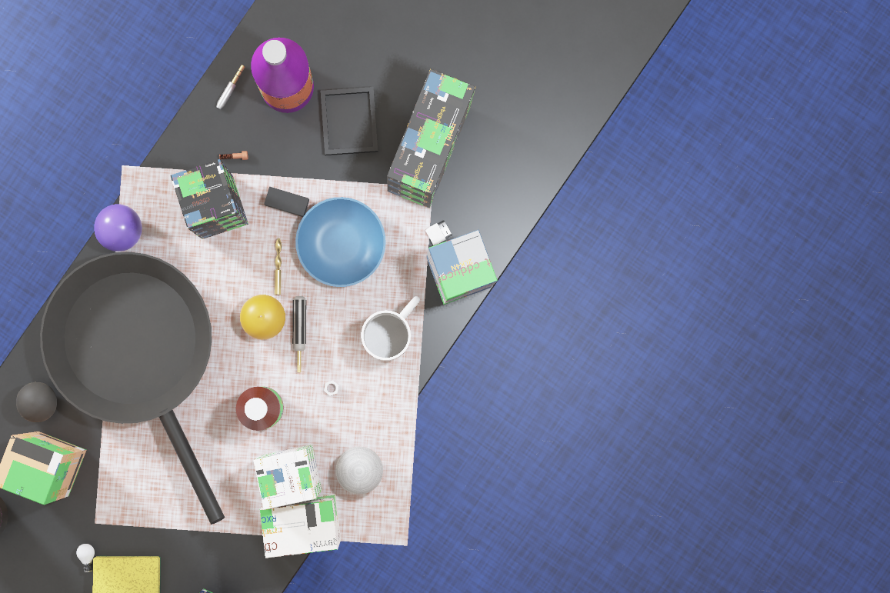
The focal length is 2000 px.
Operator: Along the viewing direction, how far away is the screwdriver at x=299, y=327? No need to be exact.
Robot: 281 cm
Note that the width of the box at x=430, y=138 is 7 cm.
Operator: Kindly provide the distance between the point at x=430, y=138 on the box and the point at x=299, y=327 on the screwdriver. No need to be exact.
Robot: 38 cm
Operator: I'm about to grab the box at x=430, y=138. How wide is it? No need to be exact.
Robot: 7 cm
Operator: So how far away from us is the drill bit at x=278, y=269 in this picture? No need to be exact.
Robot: 300 cm
